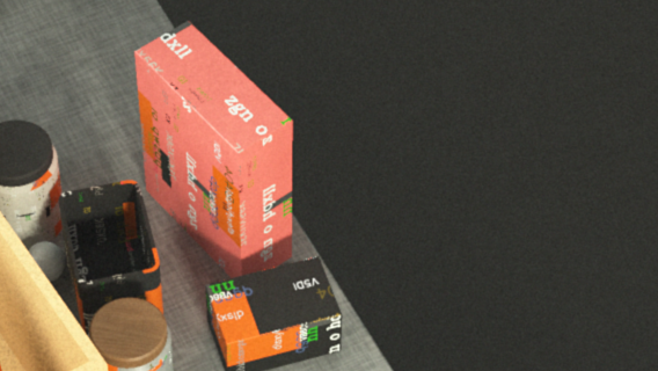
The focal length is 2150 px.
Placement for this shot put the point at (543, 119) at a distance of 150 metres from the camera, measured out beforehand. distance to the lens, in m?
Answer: 150 metres can't be right. It looks like about 3.45 metres.
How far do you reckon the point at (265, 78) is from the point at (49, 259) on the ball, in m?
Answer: It comes to 1.44 metres.
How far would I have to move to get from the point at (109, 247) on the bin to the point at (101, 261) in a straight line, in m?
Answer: Somewhere around 0.02 metres.
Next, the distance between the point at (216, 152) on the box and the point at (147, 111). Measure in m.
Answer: Looks like 0.12 metres.
